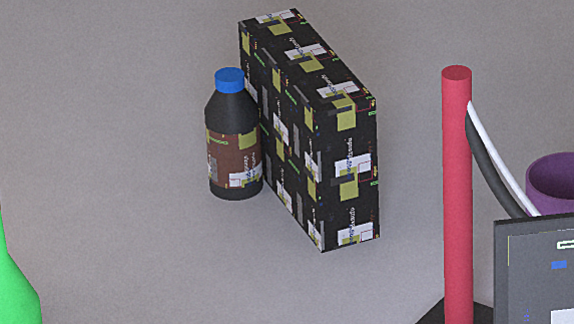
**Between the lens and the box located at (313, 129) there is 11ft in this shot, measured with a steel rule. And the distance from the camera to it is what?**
11ft from the camera.

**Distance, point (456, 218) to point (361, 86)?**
I get 1ft.

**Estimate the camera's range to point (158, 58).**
Depth: 12.7ft.

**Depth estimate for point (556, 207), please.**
The depth is 10.8ft.

